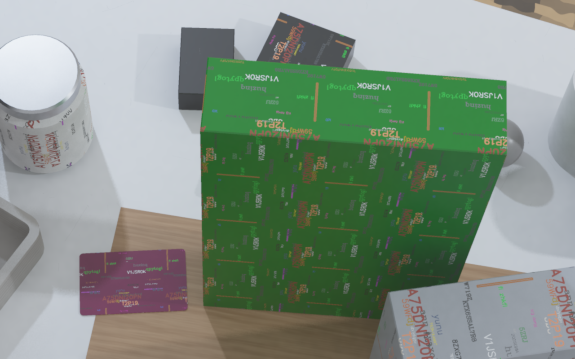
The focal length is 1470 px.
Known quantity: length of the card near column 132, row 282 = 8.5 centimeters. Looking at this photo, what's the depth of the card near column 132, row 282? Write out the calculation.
Real span = 8.5 cm, as given
Edges: (79, 284), (186, 279)
Apparent span = sqrt((186 - 79)^2 + (284 - 279)^2) = 107 px
Distance = focal length * real span / apparent span = 1470 * 8.5 / 107 = 116.8 cm
